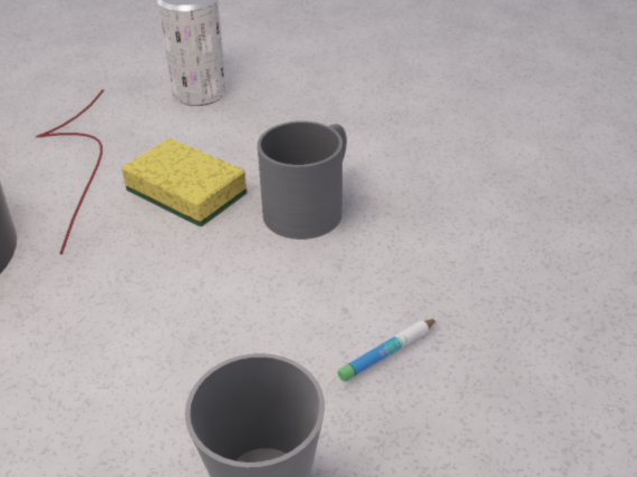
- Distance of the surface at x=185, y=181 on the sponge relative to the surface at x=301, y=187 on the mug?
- About 0.128 meters apart.
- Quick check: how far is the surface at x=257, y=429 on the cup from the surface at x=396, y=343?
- I get 0.133 meters.
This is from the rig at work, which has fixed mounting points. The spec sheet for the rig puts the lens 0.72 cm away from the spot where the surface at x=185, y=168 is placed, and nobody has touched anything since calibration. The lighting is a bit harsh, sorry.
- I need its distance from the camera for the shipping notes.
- It looks closer to 0.716 meters, so I'd double-check that 0.72 cm.
